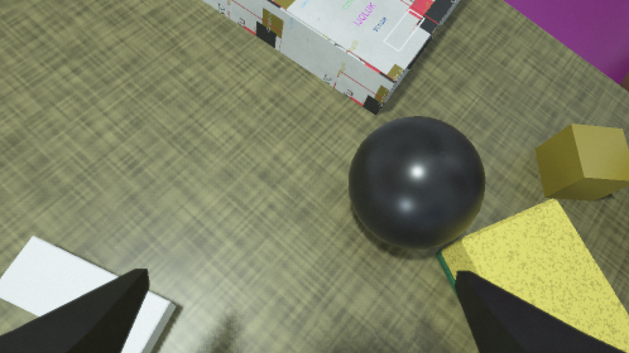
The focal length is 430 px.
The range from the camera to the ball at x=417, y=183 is 18.5 cm.
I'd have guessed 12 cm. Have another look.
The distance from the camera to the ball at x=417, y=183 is 18.5 cm.
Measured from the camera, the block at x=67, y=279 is 18.7 cm away.
